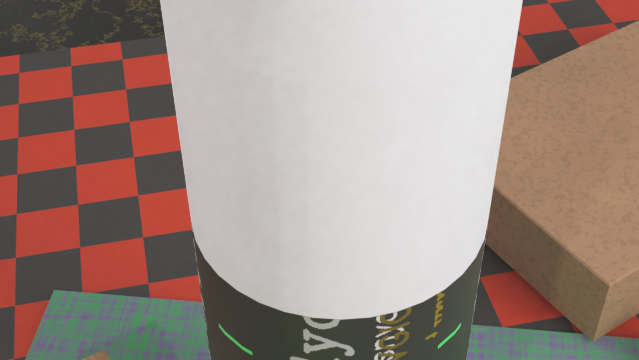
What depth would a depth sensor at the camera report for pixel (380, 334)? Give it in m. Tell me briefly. 0.26 m or so.
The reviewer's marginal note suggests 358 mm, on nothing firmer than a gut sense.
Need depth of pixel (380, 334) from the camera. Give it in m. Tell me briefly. Depth: 0.26 m.
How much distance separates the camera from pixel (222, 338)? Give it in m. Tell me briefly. Roughly 0.288 m.
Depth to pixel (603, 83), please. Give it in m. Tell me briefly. Looks like 0.517 m.
